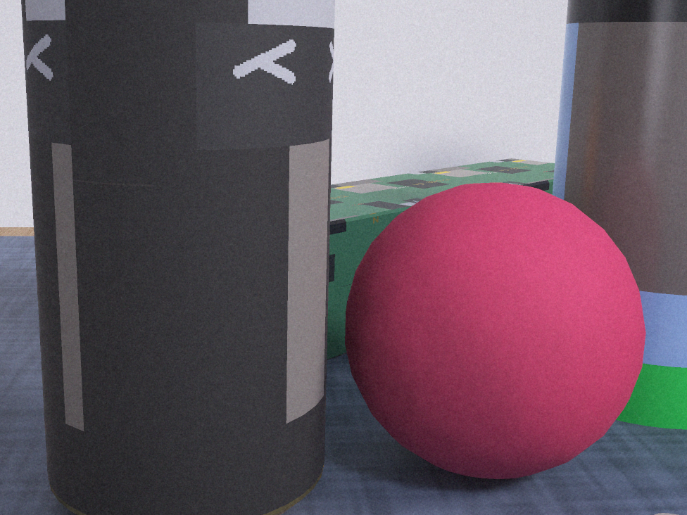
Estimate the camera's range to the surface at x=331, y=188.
28.6 cm
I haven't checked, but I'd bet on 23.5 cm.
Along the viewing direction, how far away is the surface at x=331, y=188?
28.6 cm
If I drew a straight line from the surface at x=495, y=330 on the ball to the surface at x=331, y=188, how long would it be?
14.5 cm
